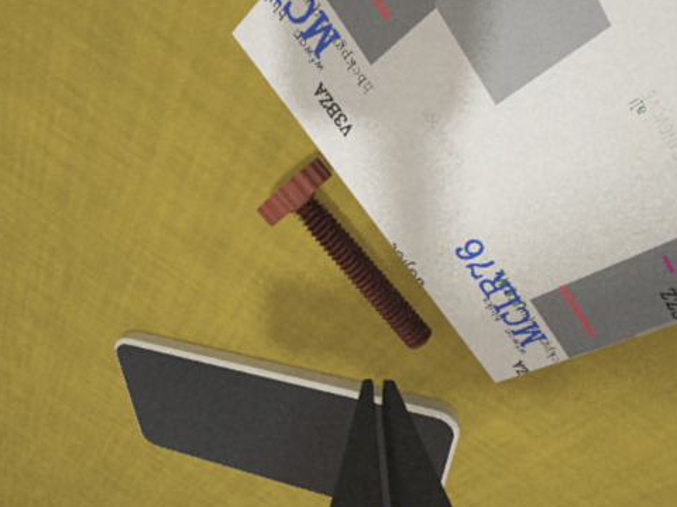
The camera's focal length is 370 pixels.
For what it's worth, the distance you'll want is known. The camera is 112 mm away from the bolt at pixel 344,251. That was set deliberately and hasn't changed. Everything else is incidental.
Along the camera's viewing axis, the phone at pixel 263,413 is 170 mm out.
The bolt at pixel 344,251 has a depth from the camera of 112 mm.
